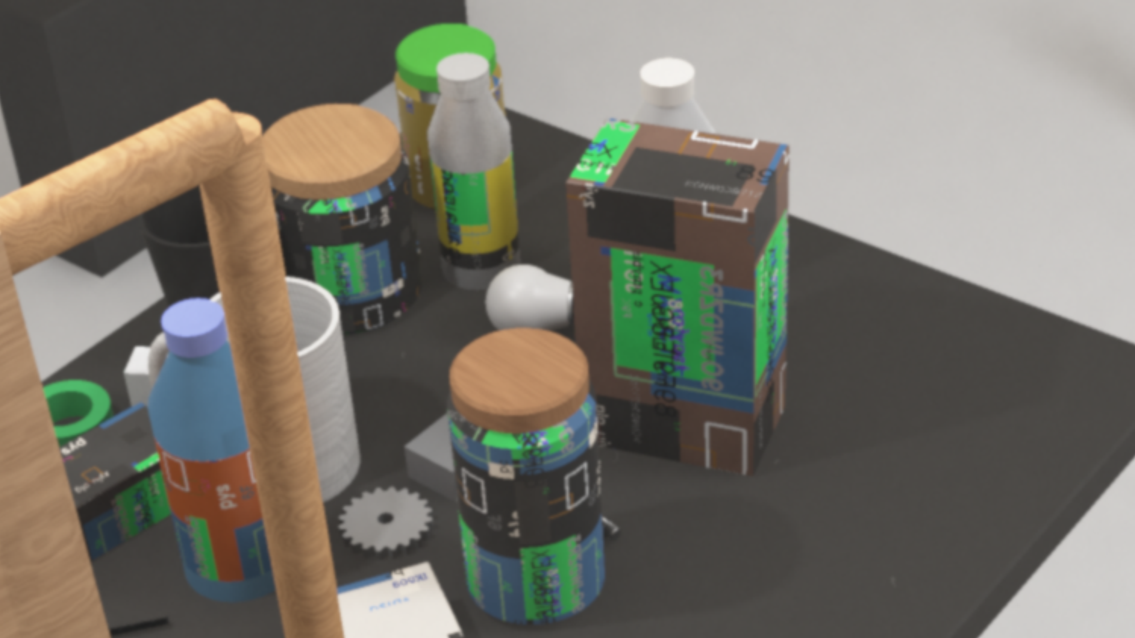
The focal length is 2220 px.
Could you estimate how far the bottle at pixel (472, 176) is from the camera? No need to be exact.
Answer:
51 inches
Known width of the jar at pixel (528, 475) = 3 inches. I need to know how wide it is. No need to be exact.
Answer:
3 inches
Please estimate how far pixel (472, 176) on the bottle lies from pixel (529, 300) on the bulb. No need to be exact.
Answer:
4 inches
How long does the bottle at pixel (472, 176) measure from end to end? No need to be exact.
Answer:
6 inches
